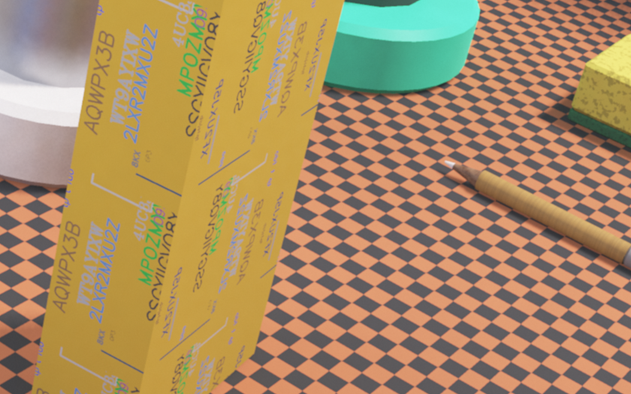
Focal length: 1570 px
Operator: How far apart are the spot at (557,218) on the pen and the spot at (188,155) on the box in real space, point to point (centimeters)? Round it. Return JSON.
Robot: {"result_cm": 29}
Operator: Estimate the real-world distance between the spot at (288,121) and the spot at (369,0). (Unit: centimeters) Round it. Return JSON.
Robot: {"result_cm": 29}
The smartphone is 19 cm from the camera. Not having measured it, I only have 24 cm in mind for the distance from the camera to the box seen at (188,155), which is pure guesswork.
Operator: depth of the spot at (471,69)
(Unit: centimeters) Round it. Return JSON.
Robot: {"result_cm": 82}
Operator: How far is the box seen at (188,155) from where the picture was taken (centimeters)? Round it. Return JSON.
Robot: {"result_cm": 44}
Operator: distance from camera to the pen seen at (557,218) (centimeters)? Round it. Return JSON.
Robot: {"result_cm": 69}
